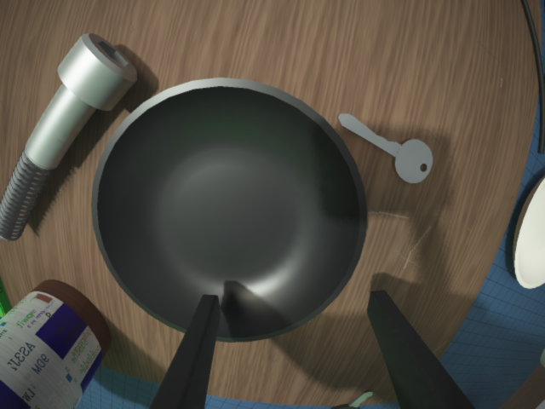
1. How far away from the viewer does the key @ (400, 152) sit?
11.4 cm
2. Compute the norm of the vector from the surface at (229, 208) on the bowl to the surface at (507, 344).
25.9 cm
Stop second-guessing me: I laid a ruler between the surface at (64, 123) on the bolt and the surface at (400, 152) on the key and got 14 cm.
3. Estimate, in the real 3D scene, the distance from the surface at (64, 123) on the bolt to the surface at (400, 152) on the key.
14 cm
